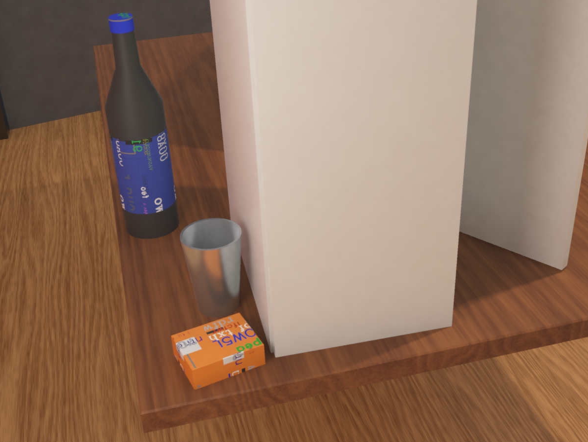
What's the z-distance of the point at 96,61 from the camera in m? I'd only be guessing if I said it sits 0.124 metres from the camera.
1.755

